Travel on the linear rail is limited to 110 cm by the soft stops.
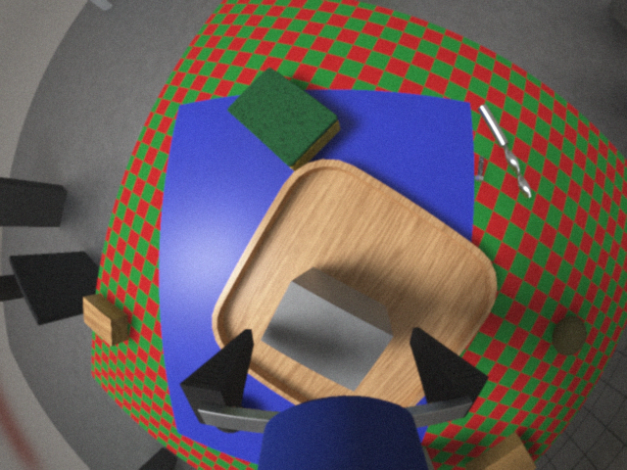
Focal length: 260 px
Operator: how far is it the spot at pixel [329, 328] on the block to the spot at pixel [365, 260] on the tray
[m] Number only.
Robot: 0.084
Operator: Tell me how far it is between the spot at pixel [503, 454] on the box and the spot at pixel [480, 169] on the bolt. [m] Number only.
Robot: 0.334
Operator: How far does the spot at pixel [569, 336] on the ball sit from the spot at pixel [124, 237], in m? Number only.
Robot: 0.533
